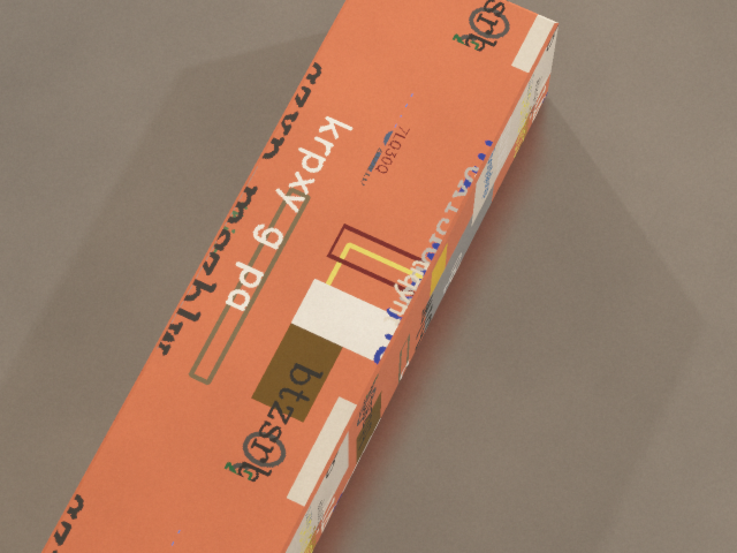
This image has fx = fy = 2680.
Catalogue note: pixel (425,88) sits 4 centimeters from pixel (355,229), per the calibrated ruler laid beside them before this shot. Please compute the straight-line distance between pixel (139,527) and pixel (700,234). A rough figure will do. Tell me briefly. It comes to 16 centimeters.
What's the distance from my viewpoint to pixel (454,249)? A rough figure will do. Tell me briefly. The depth is 64 centimeters.
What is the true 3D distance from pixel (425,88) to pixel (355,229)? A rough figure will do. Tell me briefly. No need to estimate: it's 4 centimeters.
